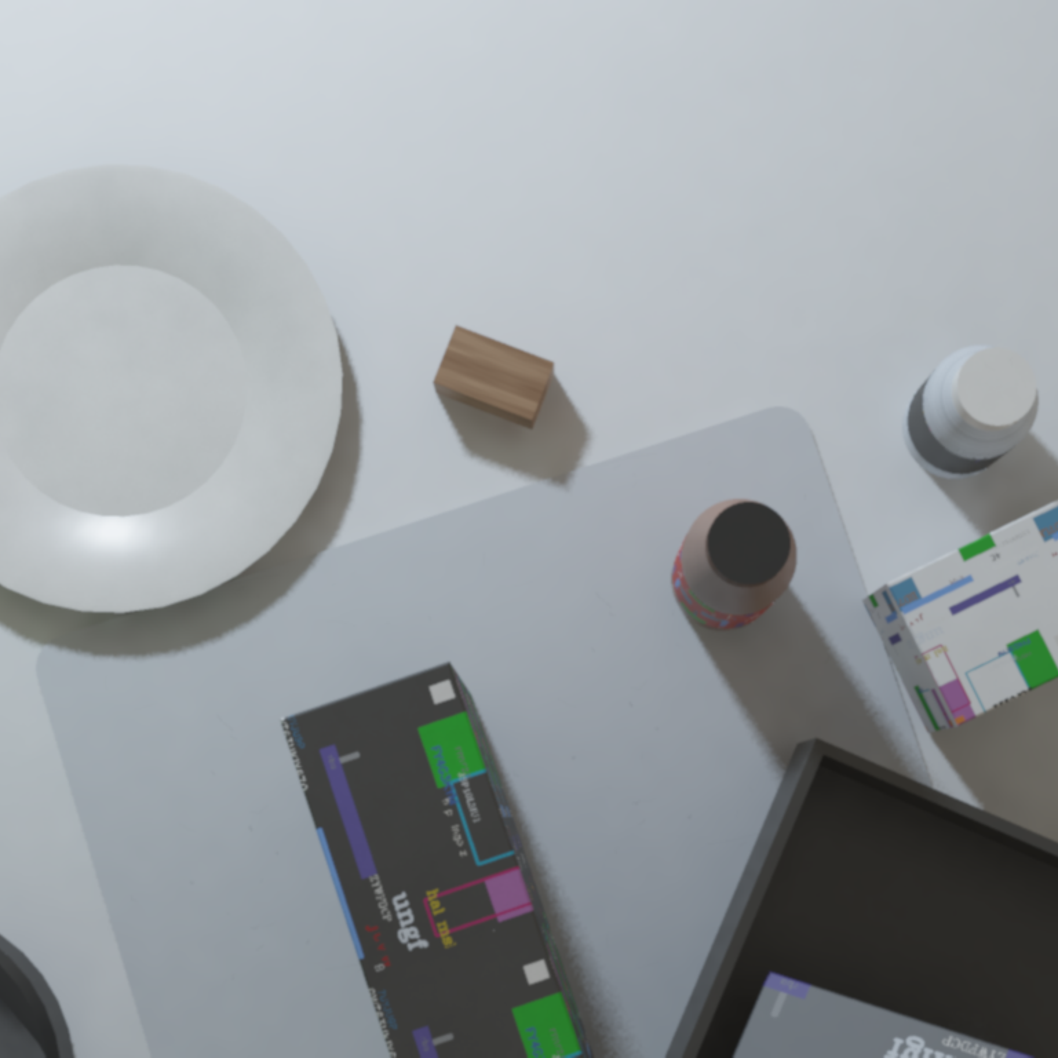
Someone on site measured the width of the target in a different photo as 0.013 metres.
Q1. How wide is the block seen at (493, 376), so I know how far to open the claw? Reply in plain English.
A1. In reality, the block seen at (493, 376) is 0.029 metres wide.

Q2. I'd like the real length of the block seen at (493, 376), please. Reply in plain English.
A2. The true length of the block seen at (493, 376), not its pixel size, is 0.045 metres.

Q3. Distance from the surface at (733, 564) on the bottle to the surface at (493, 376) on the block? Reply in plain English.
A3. Going straight from the surface at (493, 376) on the block to the surface at (733, 564) on the bottle covers 0.17 metres.

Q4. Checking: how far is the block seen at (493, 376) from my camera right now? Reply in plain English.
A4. Relative to the camera, the block seen at (493, 376) sits at a depth of 1.01 metres.

